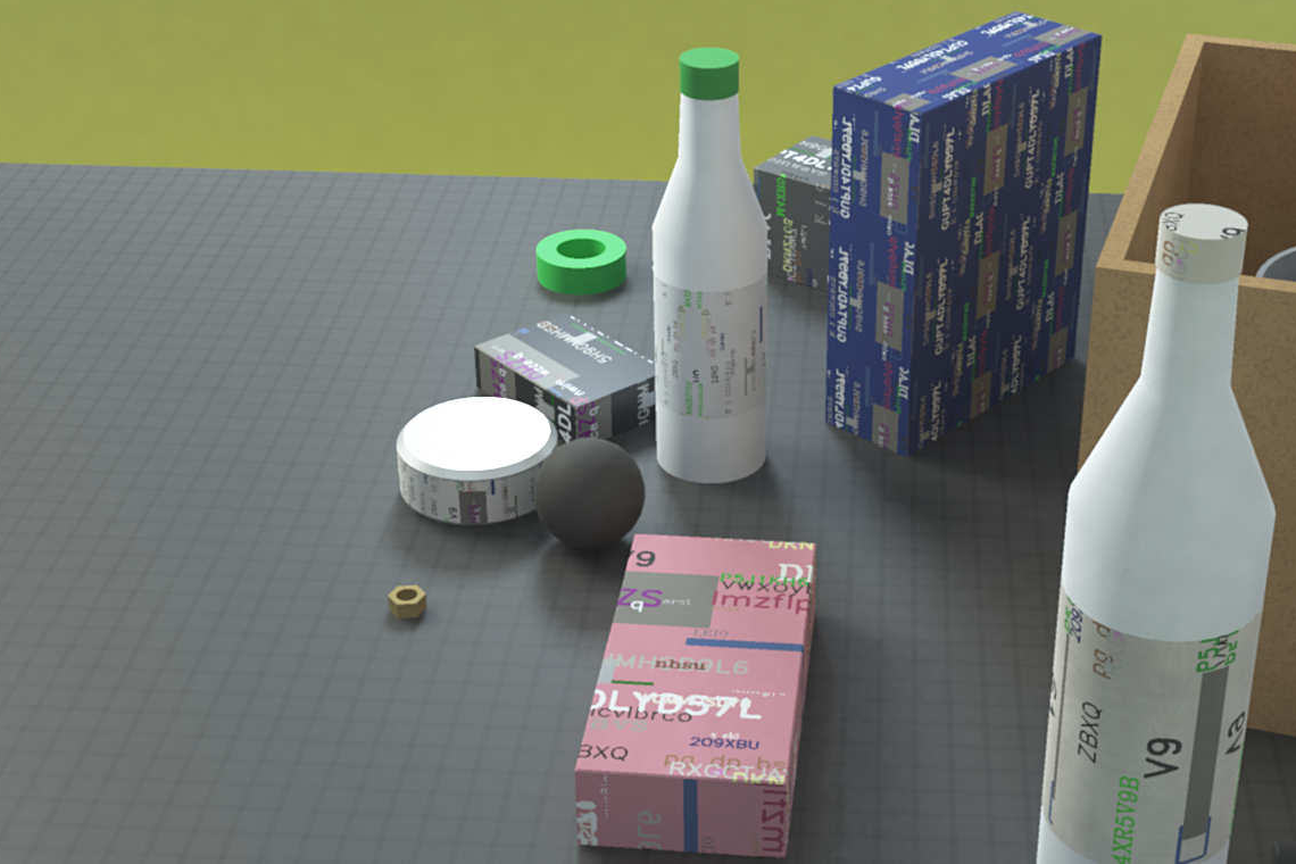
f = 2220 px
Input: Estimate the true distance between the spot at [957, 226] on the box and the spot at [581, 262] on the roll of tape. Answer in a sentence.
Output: That's roughly 30.4cm.
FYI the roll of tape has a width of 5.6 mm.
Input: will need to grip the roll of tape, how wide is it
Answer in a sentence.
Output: 5.6 mm can't be right. It looks like about 5.6cm.
